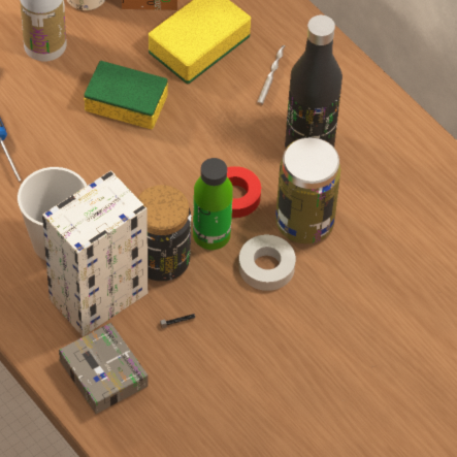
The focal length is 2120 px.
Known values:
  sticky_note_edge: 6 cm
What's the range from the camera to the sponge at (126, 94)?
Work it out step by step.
True span ≈ 9.5 cm
Edge pixels: (89, 84), (163, 105)
Span in pixels = √((163 - 89)² + (105 - 84)²) = 77 px
Depth = focal length × true span / span in pixels = 2120 × 9.5 / 77 = 261.6 cm
